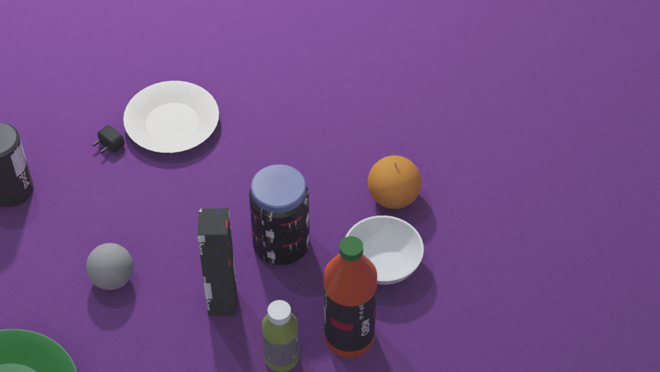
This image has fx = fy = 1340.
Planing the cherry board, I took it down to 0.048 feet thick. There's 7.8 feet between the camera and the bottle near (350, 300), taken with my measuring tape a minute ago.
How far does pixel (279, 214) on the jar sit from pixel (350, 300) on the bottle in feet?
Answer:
0.8 feet
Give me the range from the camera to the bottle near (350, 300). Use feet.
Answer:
7.8 feet
